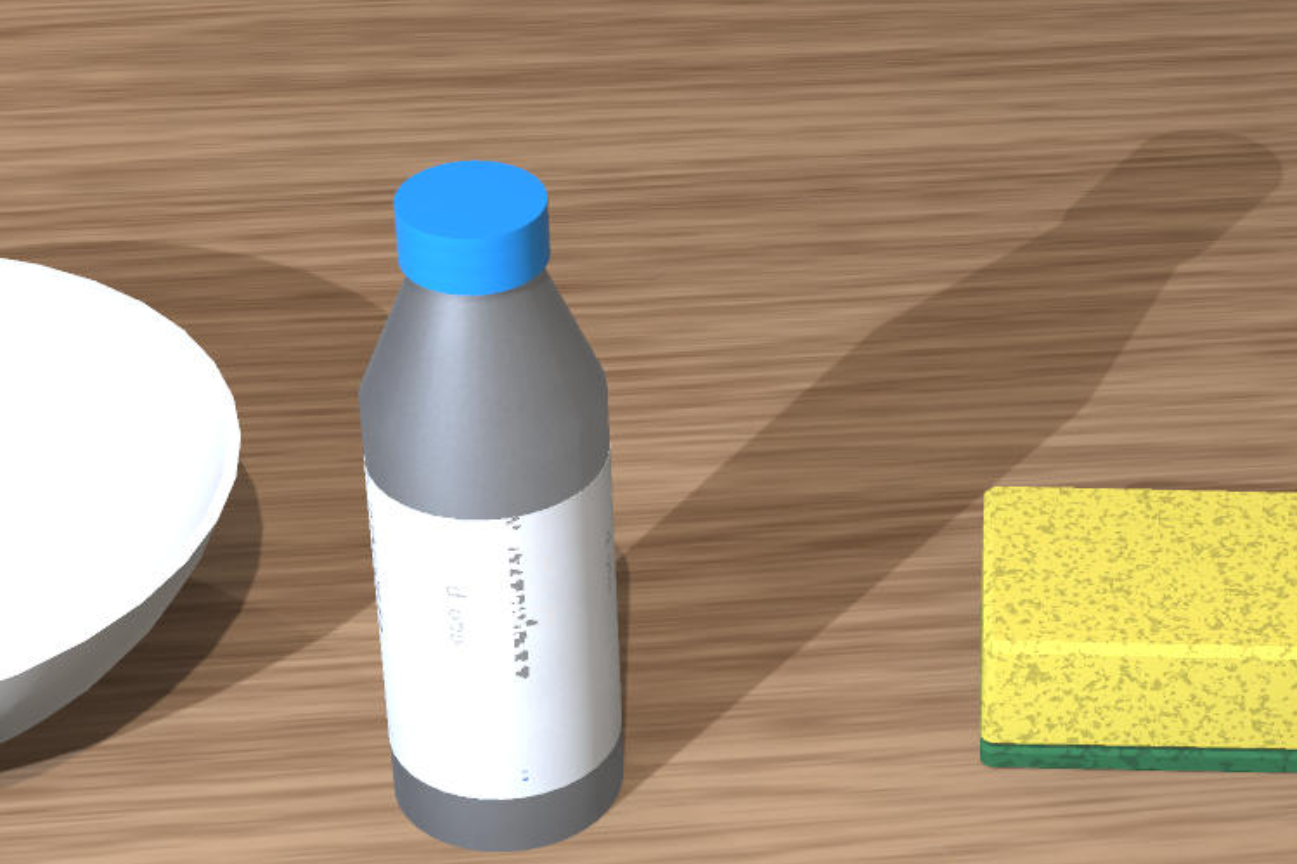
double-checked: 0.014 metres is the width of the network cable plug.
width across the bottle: 0.049 metres
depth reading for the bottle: 0.727 metres
